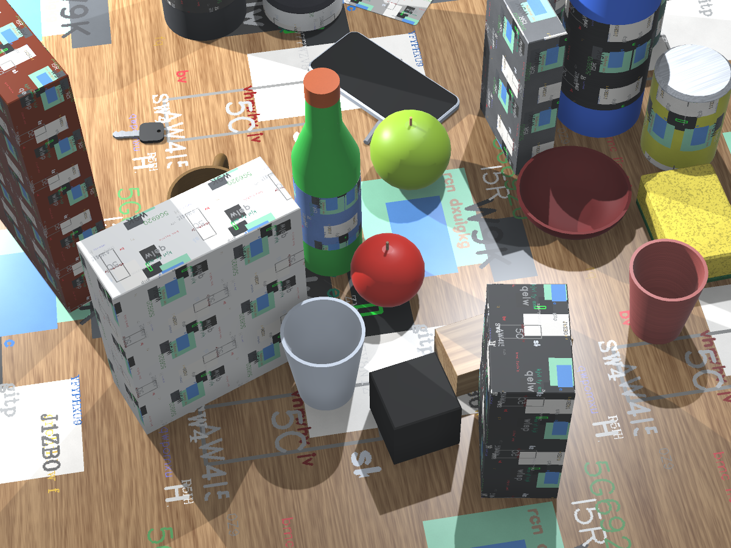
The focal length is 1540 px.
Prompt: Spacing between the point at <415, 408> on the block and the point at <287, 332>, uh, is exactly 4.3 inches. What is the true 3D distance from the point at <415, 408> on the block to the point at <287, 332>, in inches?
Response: 4.3 inches

